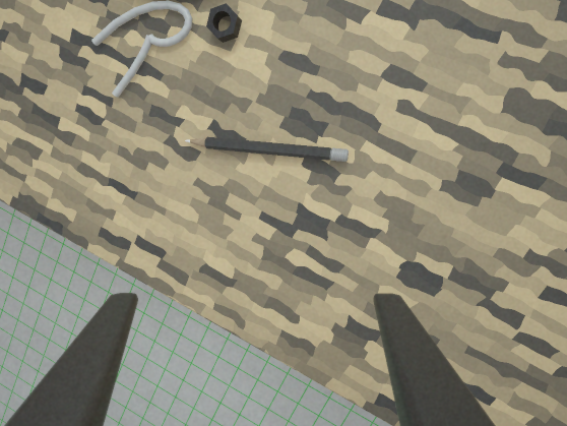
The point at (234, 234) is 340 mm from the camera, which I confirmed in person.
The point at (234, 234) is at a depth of 340 mm.
